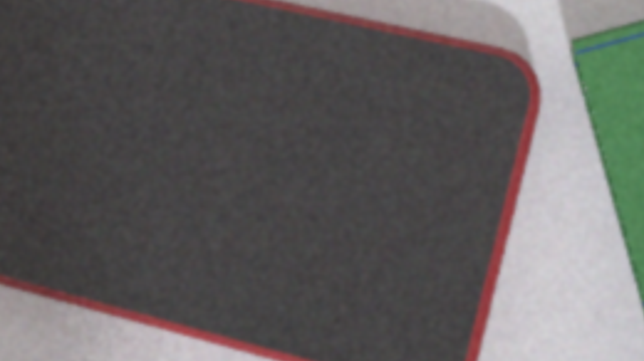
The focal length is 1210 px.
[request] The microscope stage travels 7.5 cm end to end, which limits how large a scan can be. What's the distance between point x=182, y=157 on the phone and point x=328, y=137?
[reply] The vector from point x=182, y=157 on the phone to point x=328, y=137 has a length of 2.9 cm.
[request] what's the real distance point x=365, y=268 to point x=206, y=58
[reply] Between point x=365, y=268 and point x=206, y=58, the distance is 5.2 cm.
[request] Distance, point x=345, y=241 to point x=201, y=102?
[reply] The 3D distance between point x=345, y=241 and point x=201, y=102 comes to 3.9 cm.
